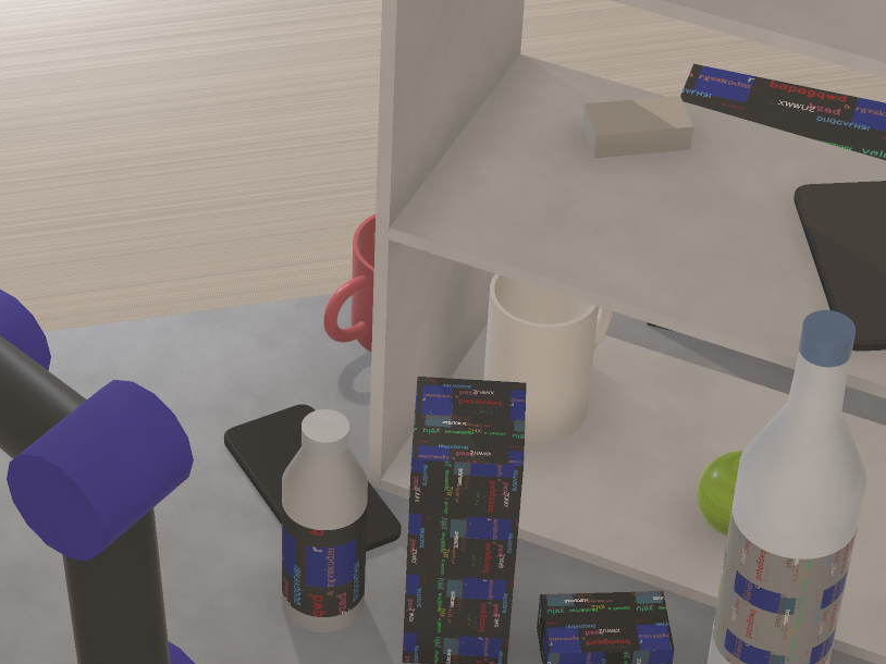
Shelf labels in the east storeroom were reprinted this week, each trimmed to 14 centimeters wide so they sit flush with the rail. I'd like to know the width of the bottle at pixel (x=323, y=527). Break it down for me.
Distance from the camera ≈ 172.2 cm
Opposite edges: (282, 520), (366, 520)
Size in pixels = 366 − 282 = 84 px
Focal length ≈ 2720 px
Actual size = distance from the camera × size in pixels ÷ focal length = 172.2 × 84 ÷ 2720 = 5.3 cm
